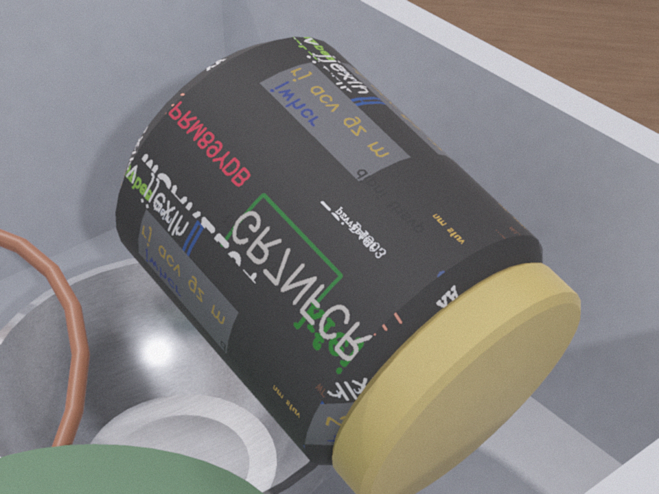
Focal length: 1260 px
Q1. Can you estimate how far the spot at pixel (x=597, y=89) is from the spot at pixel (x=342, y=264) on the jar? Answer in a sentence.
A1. Between the spot at pixel (x=342, y=264) on the jar and the spot at pixel (x=597, y=89), the distance is 191 cm.

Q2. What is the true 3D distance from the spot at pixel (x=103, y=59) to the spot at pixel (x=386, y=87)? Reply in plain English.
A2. Straight-line distance, the spot at pixel (x=103, y=59) to the spot at pixel (x=386, y=87): 11.3 cm.

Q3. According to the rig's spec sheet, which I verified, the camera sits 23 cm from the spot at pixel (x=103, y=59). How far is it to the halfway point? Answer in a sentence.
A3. It works out to 11.5 cm.

